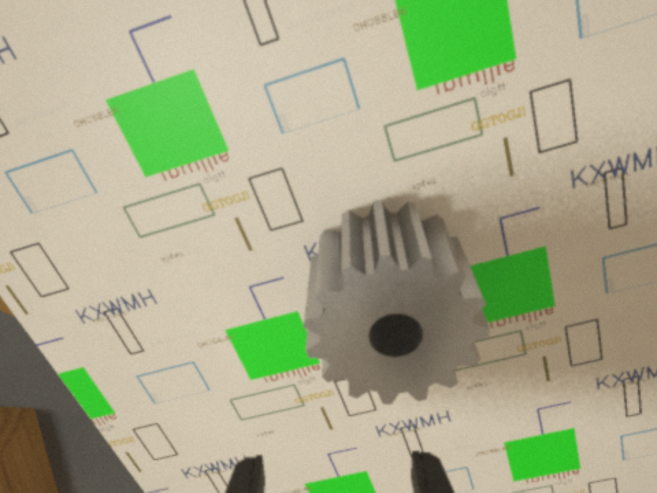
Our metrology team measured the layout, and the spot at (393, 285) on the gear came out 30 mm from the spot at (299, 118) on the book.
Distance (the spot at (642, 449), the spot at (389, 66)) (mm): 99
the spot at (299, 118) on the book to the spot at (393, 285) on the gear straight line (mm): 30
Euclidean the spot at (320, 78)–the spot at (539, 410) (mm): 80
